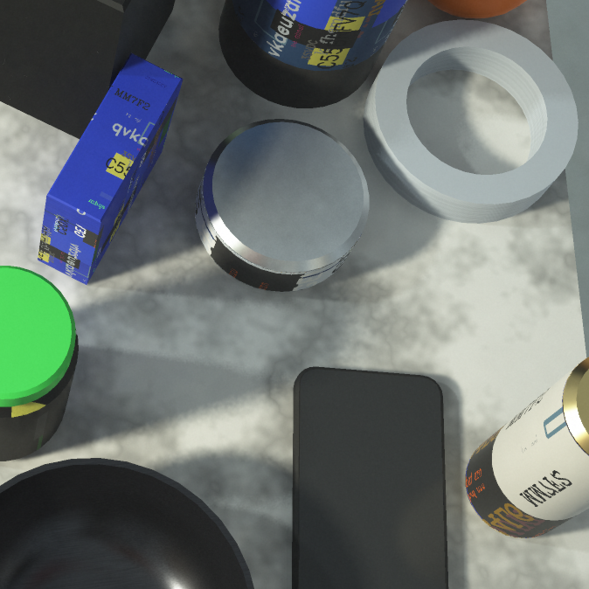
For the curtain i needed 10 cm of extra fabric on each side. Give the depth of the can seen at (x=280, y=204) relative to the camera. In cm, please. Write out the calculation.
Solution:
Real span ≈ 8.3 cm
Endpoints: (205, 167), (355, 242)
Apparent span = √((355 − 205)² + (242 − 167)²) = 168 px
Focal length ≈ 1490 px
Depth = focal length × real span ÷ apparent span = 1490 × 8.3 ÷ 168 = 73.6 cm
